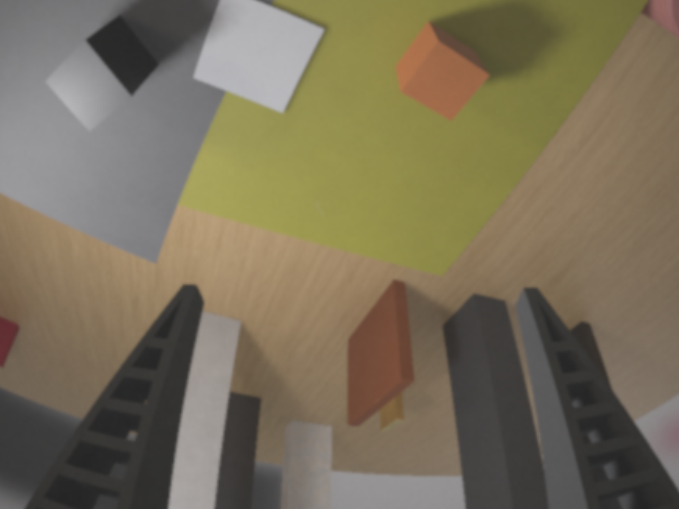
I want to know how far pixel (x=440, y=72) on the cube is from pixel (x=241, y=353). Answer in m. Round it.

Approx. 2.19 metres.

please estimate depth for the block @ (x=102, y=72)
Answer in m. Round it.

Approx. 0.24 metres.

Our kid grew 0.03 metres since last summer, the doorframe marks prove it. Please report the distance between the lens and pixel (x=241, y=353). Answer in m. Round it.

Approx. 2.25 metres.

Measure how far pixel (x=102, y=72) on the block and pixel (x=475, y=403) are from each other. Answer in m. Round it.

Approx. 1.66 metres.

